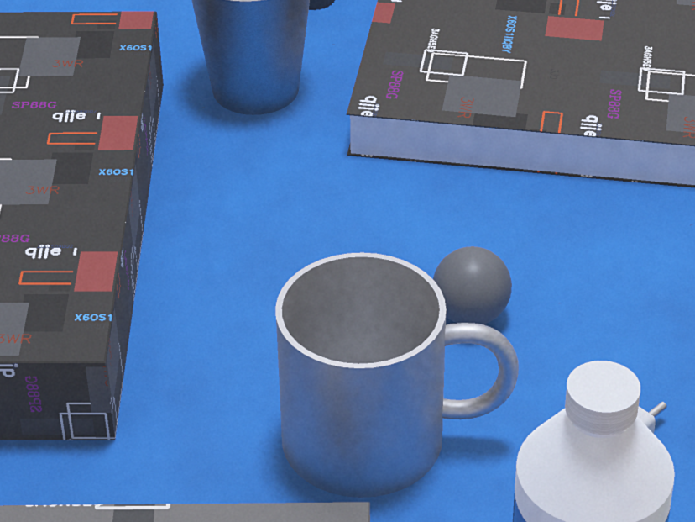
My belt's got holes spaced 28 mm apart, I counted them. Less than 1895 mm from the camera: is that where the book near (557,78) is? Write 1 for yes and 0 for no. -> 1
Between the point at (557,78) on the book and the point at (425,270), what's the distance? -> I get 163 mm.
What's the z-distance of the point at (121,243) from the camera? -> It's roughly 1058 mm from the lens.
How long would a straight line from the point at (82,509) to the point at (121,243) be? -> ~172 mm
